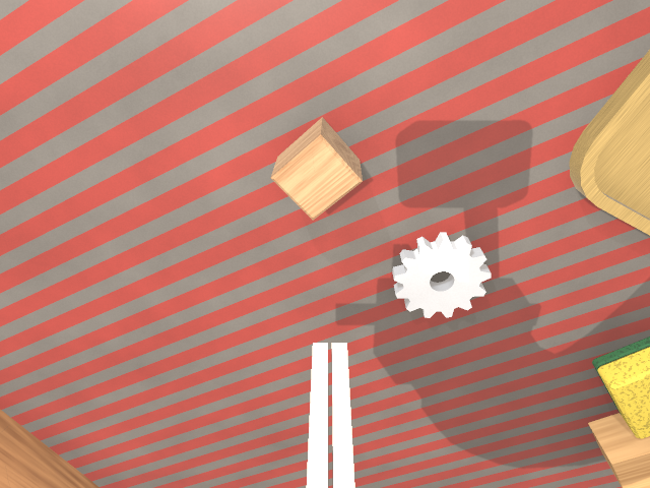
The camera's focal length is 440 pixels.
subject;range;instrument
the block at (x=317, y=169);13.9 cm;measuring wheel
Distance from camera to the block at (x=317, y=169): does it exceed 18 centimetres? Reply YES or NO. NO.
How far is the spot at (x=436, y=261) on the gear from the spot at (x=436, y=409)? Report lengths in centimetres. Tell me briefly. It comes to 9.6 centimetres.
